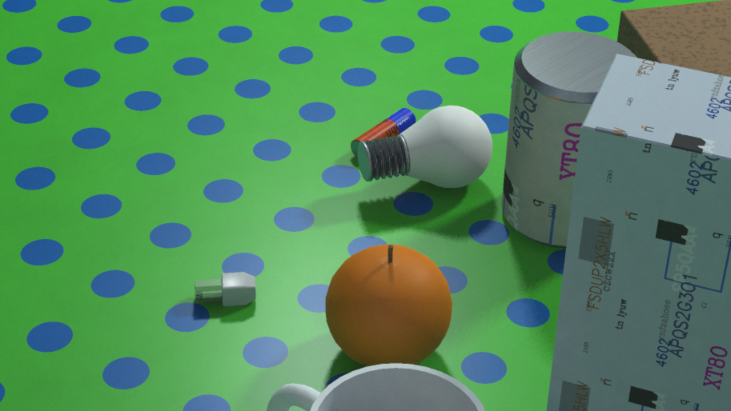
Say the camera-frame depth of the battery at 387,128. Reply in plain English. Looks like 946 mm.
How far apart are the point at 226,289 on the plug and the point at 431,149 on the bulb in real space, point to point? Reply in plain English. I'd say 157 mm.
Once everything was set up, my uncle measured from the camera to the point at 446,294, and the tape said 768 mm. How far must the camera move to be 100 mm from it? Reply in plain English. That would be 668 mm.
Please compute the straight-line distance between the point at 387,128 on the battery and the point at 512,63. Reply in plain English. It comes to 138 mm.
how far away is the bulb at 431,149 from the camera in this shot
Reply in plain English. That's 886 mm.
